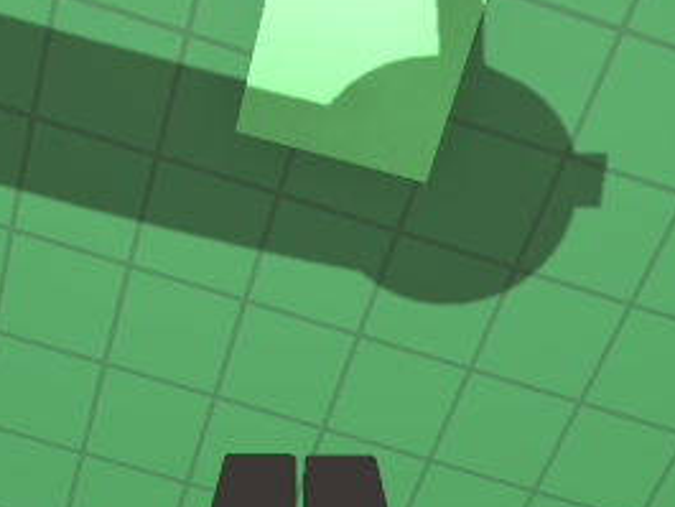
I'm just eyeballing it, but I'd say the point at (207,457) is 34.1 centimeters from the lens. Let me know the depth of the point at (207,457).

42.6 centimeters

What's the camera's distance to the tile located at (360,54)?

33.8 centimeters

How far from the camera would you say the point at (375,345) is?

39.8 centimeters

